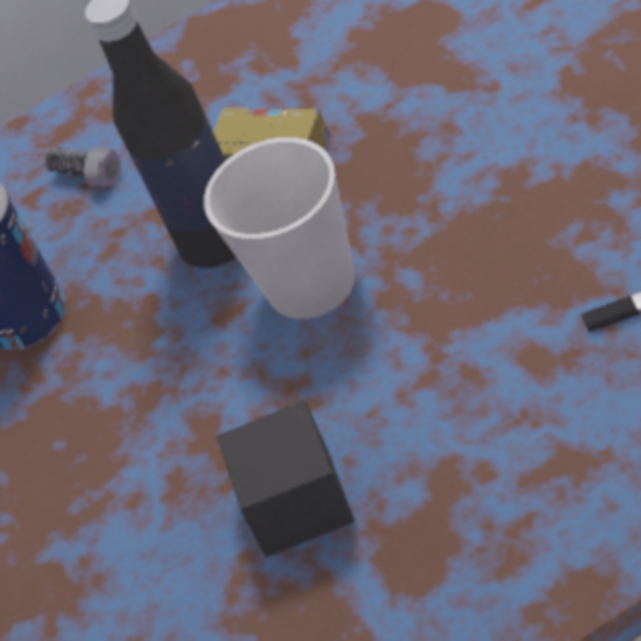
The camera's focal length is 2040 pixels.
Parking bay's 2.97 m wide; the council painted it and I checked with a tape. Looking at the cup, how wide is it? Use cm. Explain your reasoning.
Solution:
Depth: about 134.6 cm
Endpoints: (242, 261), (337, 193)
Size in the image = sqrt((337 - 242)^2 + (261 - 193)^2) = 117 px
Actual size = depth * size in the image / focal length = 134.6 * 117 / 2040 = 7.7 cm
